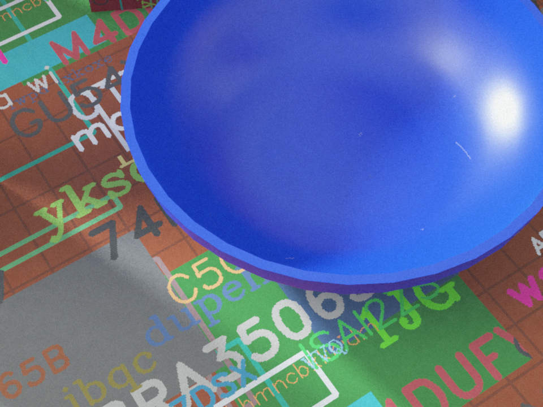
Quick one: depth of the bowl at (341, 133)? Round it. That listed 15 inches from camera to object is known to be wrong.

I'd say 14 inches.

